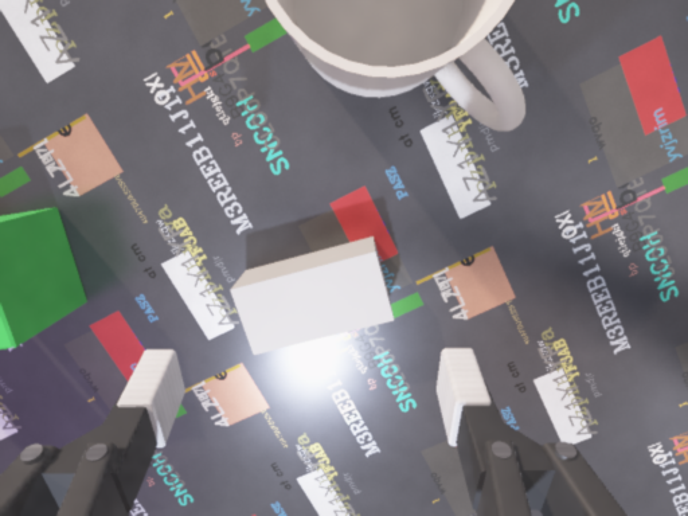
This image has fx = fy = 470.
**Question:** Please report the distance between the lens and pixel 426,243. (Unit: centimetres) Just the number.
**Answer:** 26.3

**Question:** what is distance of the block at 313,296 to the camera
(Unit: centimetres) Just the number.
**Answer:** 23.7

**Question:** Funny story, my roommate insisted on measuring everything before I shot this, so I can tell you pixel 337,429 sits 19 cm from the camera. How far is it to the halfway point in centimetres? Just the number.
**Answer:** 9.5

